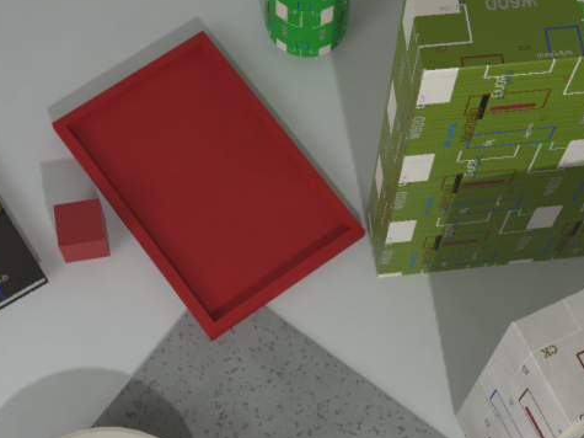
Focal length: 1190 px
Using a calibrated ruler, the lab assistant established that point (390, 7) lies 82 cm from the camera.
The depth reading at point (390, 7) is 82 cm.
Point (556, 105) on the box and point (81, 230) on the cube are 31 cm apart.
